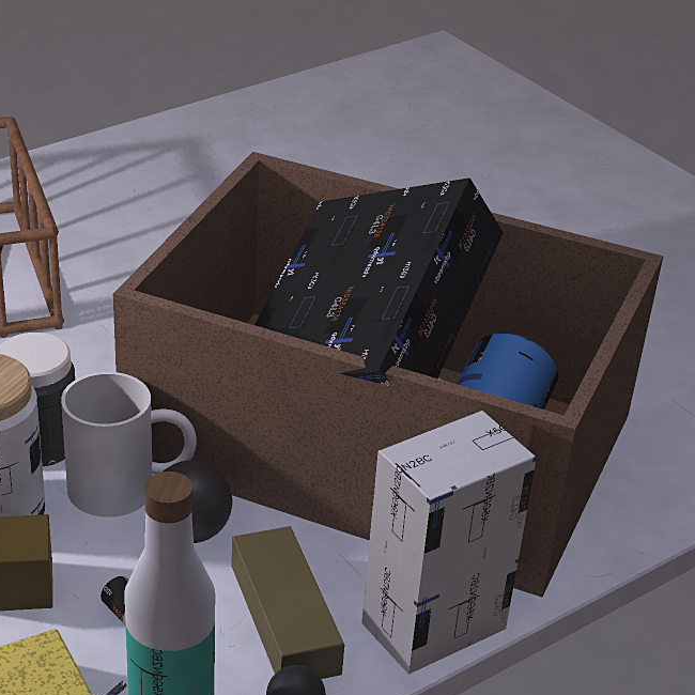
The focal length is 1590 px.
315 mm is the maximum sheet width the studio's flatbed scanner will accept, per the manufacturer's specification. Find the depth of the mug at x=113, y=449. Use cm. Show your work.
Actual size ≈ 10.8 cm
Endpoints: (64, 447), (196, 438)
Apparent size = √((196 - 64)² + (447 - 438)²) = 132 px
Distance = focal length × actual size / apparent size = 1590 × 10.8 / 132 = 130.1 cm
